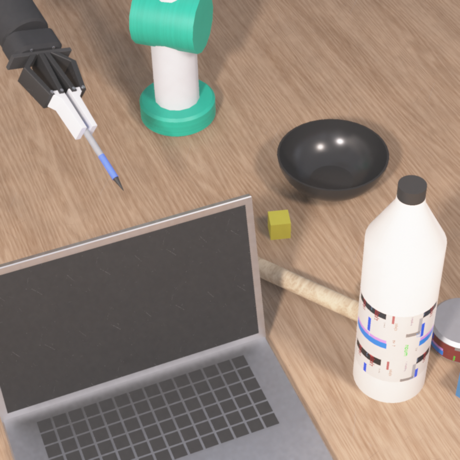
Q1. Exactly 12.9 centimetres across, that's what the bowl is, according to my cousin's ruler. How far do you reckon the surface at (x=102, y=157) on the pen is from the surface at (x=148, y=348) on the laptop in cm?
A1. Approximately 20 centimetres.

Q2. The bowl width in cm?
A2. 12.9 centimetres.

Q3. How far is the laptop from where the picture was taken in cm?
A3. Approximately 108 centimetres.

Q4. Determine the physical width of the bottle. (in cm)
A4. Approximately 7 centimetres.

